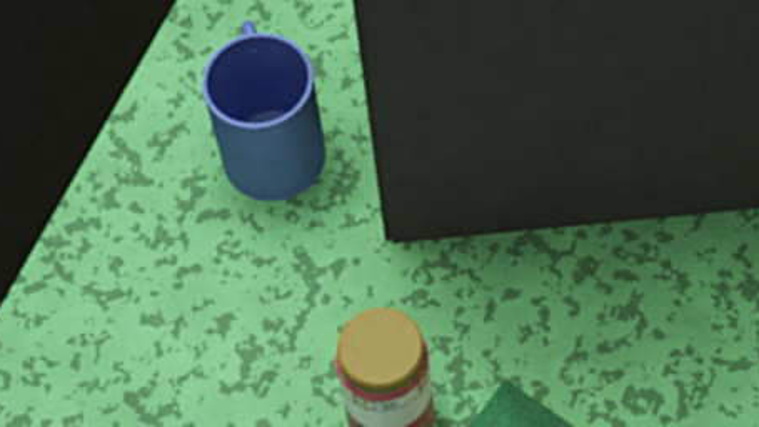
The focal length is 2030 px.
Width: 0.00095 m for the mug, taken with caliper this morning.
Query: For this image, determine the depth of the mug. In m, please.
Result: roughly 1.57 m
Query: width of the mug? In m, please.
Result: 0.00095 m can't be right. It looks like about 0.08 m.
